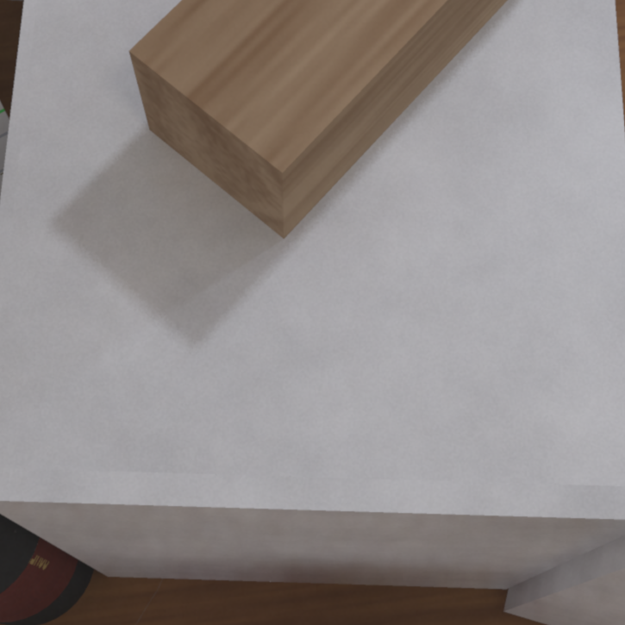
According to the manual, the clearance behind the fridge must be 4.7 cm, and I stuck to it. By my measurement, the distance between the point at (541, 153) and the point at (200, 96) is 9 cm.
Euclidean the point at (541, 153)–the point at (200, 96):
9 cm
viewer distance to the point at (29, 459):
26.1 cm
